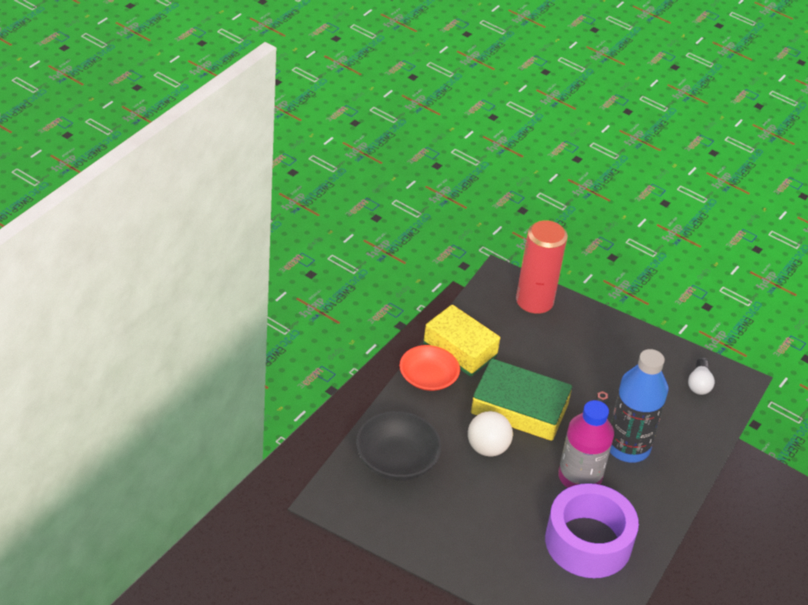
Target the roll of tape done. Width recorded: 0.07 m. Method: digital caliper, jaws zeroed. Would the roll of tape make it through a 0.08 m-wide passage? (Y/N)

Y

